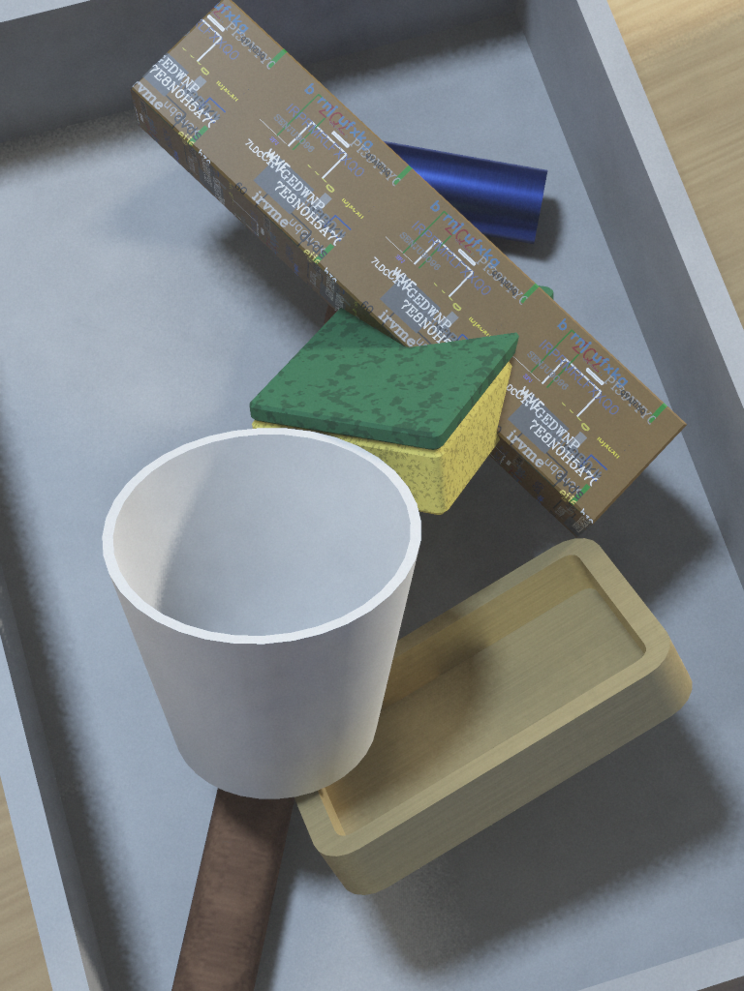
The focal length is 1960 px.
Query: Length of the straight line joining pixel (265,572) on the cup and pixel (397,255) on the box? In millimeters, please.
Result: The distance is about 108 millimeters.
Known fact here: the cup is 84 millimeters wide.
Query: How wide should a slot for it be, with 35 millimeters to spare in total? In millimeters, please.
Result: Going by the figure you gave, it's 119 millimeters.
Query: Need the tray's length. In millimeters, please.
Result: 119 millimeters.
